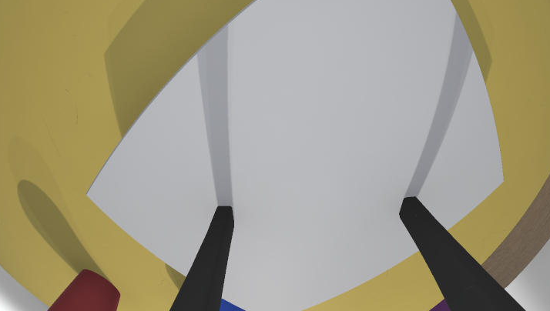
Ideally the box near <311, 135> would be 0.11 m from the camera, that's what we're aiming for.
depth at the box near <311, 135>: 0.084 m.
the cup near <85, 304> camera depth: 0.169 m.
